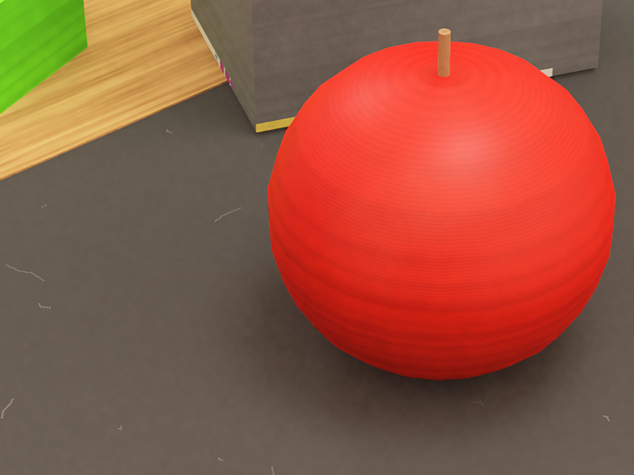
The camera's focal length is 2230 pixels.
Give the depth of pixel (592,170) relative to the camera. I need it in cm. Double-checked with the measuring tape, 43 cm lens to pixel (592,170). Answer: 43 cm
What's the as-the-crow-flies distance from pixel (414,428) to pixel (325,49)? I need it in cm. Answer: 11 cm
